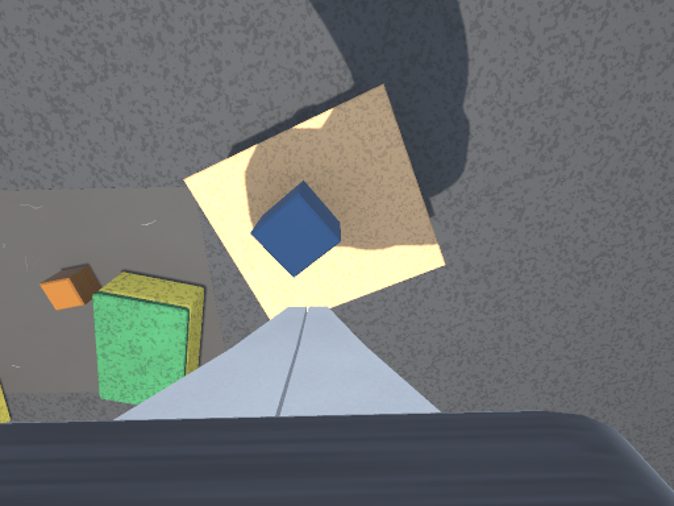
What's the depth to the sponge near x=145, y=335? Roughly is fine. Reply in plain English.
Roughly 26 cm from the viewpoint.
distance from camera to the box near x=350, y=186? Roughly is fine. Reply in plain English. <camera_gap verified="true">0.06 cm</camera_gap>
That 0.06 cm doesn't fit this picture. I'd estimate 18 cm.
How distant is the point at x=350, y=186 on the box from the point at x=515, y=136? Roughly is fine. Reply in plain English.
14 cm or so.
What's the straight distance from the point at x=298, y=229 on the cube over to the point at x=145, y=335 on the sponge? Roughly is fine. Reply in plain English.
About 18 cm.
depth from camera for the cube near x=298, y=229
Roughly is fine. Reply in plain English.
Somewhere near 15 cm.
